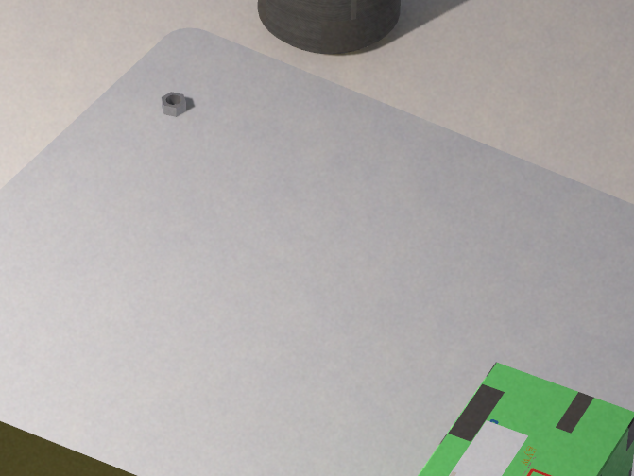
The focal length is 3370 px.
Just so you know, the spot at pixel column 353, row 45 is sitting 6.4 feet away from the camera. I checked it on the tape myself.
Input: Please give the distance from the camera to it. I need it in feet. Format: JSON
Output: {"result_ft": 6.4}
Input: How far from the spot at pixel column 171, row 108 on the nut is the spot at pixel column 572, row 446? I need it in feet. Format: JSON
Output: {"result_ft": 1.3}
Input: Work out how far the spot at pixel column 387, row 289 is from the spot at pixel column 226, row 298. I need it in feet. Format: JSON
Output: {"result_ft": 0.3}
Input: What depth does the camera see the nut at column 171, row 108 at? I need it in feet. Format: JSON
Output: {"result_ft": 6.3}
